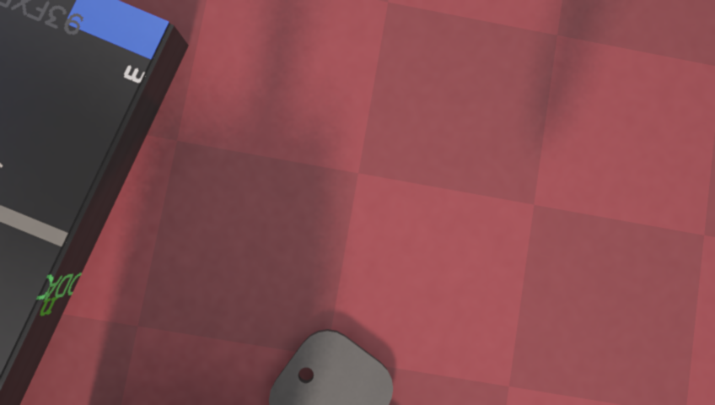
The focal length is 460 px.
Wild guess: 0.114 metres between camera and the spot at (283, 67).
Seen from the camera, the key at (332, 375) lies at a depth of 0.117 metres.
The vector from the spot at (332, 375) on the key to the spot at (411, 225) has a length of 0.044 metres.
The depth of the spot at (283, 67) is 0.126 metres.
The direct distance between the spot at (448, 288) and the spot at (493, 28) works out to 0.074 metres.
